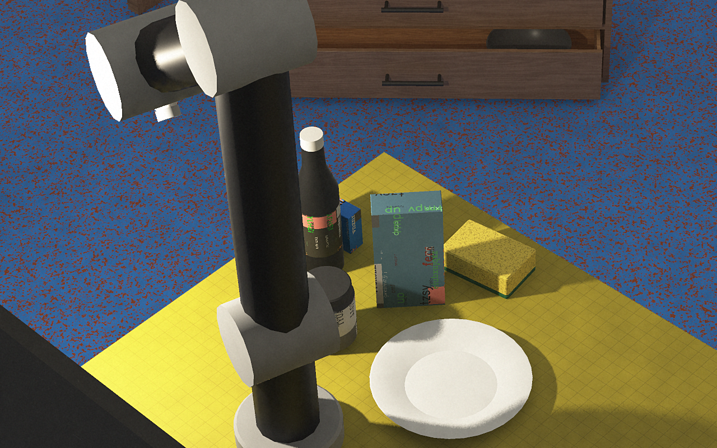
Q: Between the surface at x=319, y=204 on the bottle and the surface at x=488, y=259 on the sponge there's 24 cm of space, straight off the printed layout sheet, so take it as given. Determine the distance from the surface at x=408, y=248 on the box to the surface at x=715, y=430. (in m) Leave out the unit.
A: 0.45
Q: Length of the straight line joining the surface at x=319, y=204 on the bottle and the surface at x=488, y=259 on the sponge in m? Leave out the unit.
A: 0.24
